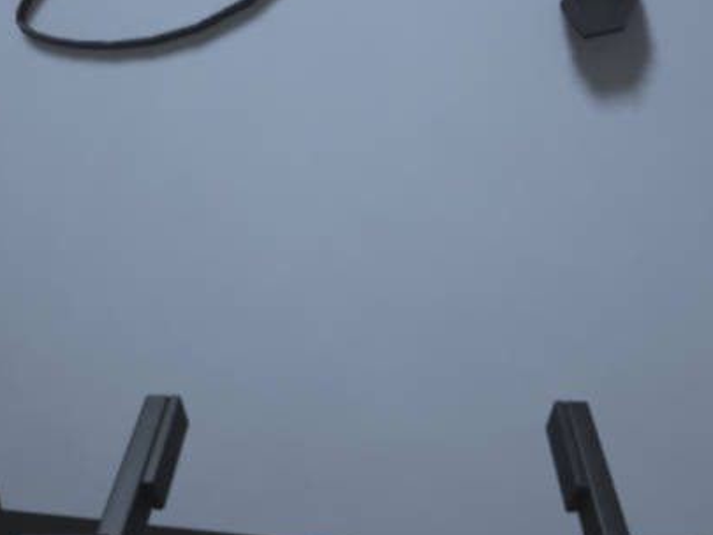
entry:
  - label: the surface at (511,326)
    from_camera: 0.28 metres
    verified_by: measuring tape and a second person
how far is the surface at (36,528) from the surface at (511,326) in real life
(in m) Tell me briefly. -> It comes to 1.932 metres.
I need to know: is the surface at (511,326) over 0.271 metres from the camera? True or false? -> true
